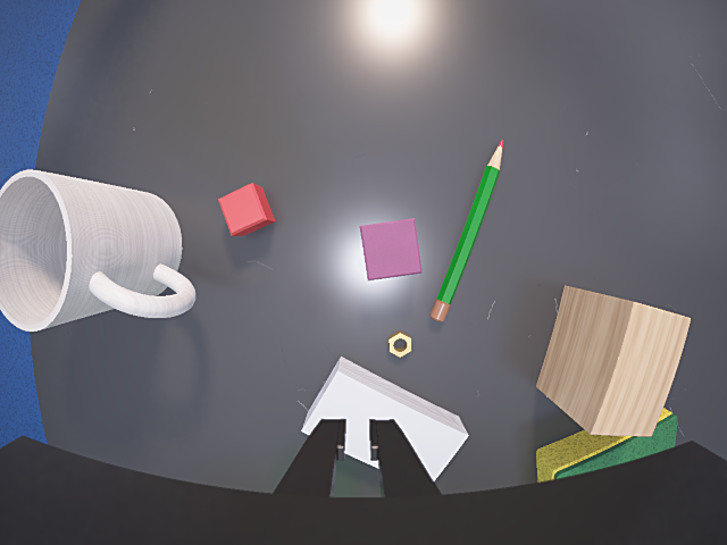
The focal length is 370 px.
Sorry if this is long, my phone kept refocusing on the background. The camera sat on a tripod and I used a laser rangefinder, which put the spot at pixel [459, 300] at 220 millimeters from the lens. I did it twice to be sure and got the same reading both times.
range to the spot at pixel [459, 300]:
220 millimeters
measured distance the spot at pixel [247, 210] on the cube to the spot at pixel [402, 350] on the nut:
120 millimeters
